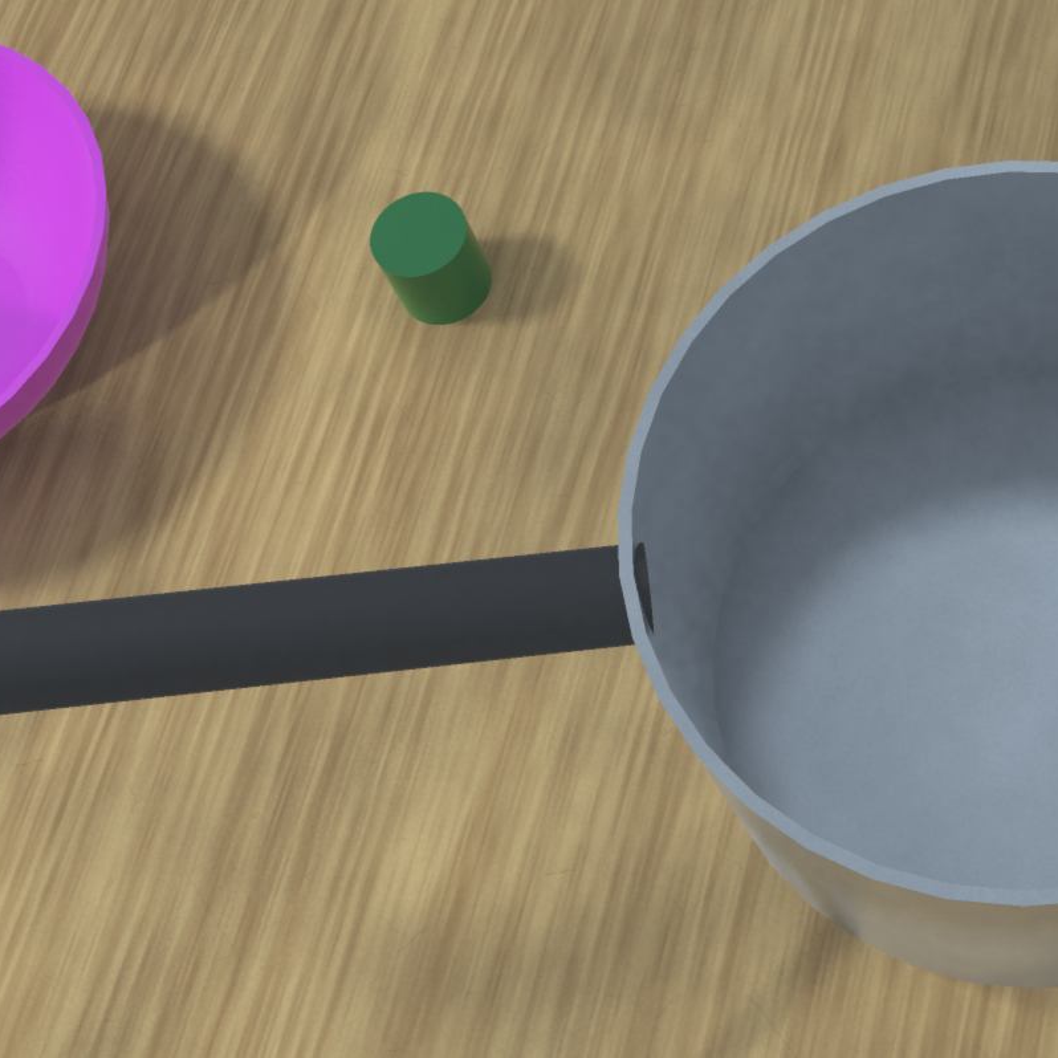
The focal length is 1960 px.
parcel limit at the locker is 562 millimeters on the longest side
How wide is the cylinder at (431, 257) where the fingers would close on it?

Around 27 millimeters

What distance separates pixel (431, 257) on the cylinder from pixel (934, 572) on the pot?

Around 164 millimeters

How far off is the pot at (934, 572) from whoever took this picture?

Around 503 millimeters

